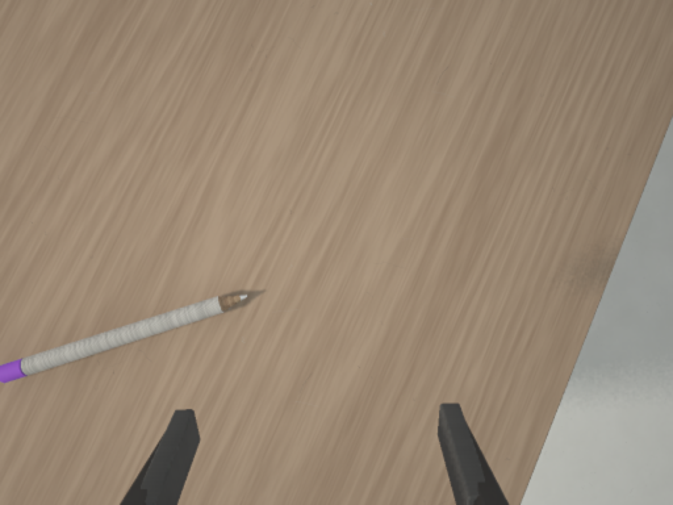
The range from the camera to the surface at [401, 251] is 26.3 cm.
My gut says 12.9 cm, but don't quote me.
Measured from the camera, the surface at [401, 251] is 26.3 cm away.
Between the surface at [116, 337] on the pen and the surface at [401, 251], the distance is 17 cm.
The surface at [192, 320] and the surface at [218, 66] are 15.2 cm apart.
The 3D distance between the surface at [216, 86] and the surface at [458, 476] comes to 24 cm.
